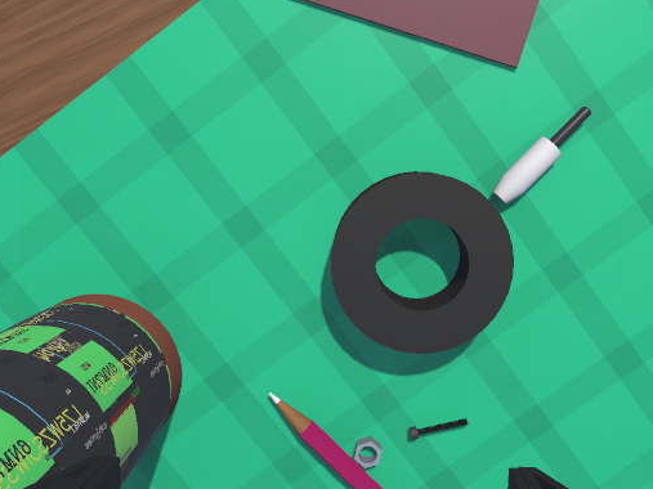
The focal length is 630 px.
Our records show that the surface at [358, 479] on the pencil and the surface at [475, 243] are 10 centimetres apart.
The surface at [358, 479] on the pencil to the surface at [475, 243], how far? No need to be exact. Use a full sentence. The straight-line distance between the surface at [358, 479] on the pencil and the surface at [475, 243] is 10 centimetres.
